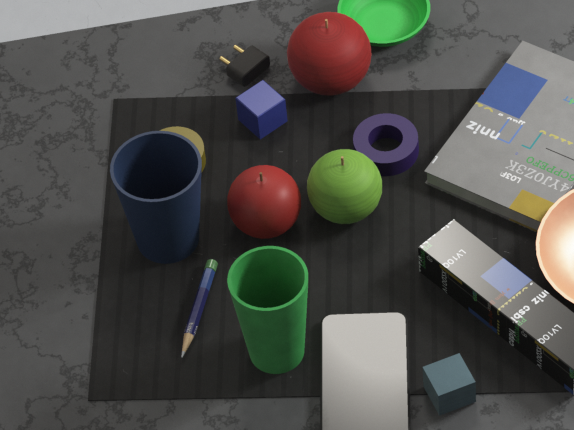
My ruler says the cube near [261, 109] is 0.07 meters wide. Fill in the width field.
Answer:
No need to estimate: it's 0.07 meters.
